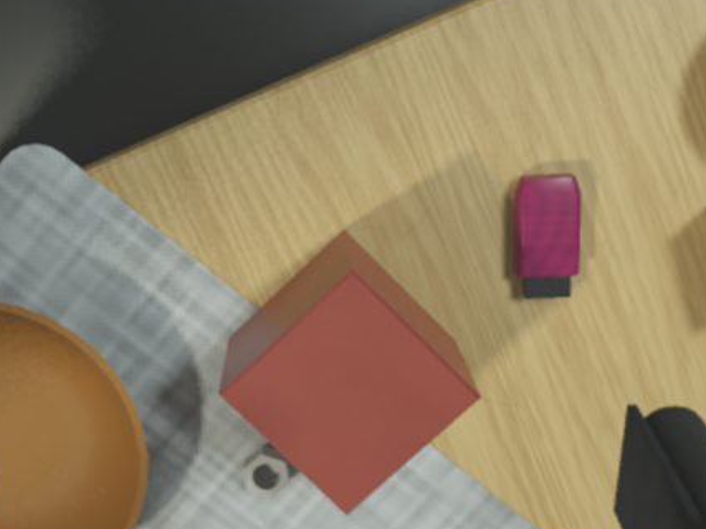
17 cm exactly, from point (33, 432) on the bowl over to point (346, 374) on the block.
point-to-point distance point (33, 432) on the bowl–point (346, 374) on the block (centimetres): 17
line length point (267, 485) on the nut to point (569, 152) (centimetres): 20.9
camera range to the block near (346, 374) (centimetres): 42
